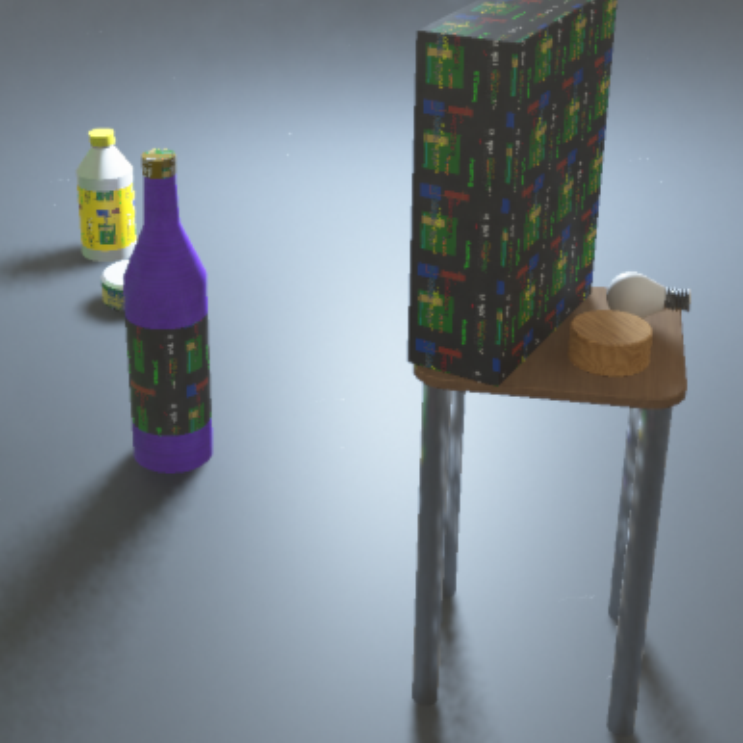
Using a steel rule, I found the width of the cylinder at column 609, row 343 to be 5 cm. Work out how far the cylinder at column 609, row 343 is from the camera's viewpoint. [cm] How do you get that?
Actual size ≈ 5.0 cm (from the question)
Opposite edges: (571, 339), (649, 347)
Size in pixels = √((649 − 571)² + (347 − 339)²) = 78 px
Focal length ≈ 1420 px
Depth = focal length × actual size ÷ size in pixels = 1420 × 5.0 ÷ 78 = 91.0 cm
